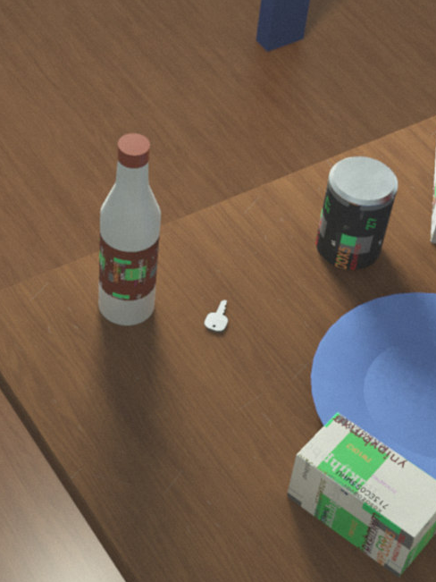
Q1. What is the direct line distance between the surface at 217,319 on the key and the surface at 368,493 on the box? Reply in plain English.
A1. The 3D distance between the surface at 217,319 on the key and the surface at 368,493 on the box comes to 0.294 m.

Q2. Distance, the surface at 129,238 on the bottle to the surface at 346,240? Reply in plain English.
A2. In the real scene, the surface at 129,238 on the bottle and the surface at 346,240 are separated by 0.267 m, point to point.

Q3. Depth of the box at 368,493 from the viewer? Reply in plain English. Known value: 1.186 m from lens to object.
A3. Along the camera's viewing axis, the box at 368,493 is 1.186 m out.

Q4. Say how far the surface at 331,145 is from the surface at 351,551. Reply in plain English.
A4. A straight line from the surface at 331,145 to the surface at 351,551 would be 1.83 m long.

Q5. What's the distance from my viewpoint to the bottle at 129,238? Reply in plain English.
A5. The distance between the lens and the bottle at 129,238 is 1.284 m.

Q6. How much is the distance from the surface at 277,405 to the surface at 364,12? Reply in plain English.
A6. Straight-line distance, the surface at 277,405 to the surface at 364,12: 2.144 m.

